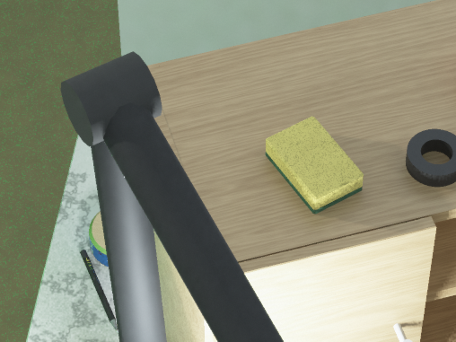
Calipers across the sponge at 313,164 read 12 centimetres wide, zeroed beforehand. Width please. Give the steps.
Real size = 12.0 cm, as given
Answer: 12.0 cm
